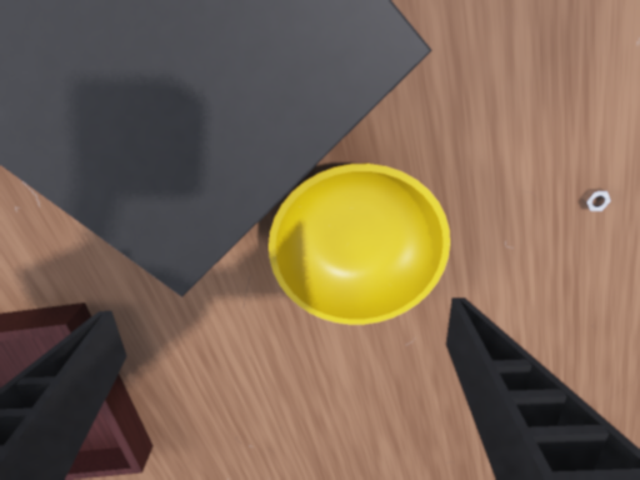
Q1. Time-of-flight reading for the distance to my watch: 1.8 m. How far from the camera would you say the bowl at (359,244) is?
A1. About 0.22 m.

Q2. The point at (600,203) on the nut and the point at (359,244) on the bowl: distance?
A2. About 0.12 m.

